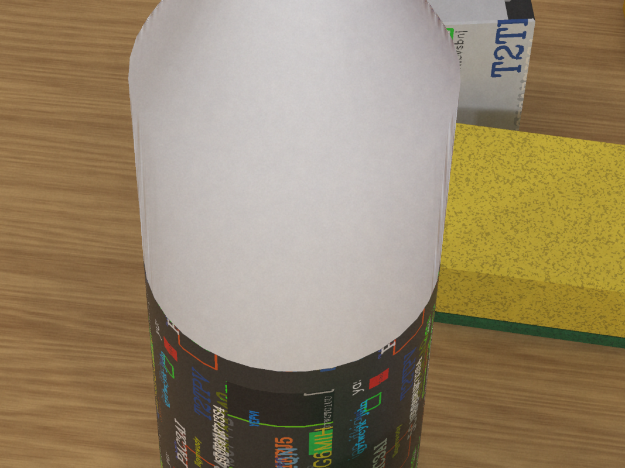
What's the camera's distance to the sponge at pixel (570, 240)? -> 726 mm
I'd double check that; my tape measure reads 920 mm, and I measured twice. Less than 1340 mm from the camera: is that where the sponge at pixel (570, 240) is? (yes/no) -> Yes
